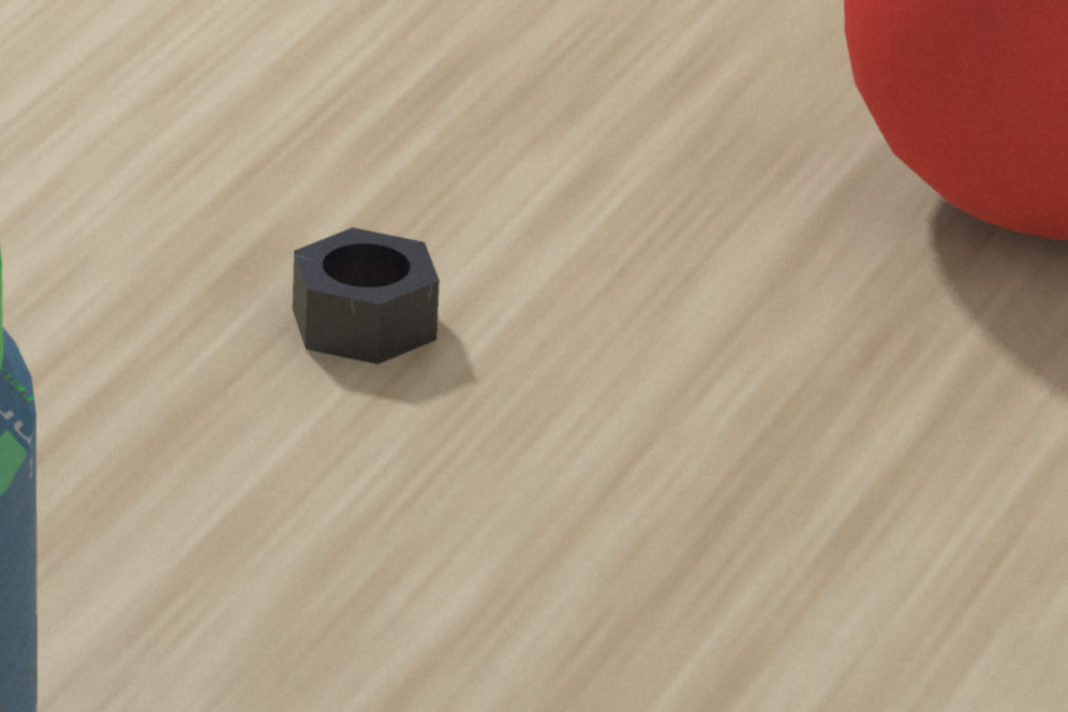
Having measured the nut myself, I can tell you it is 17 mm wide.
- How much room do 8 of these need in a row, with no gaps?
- 136 mm
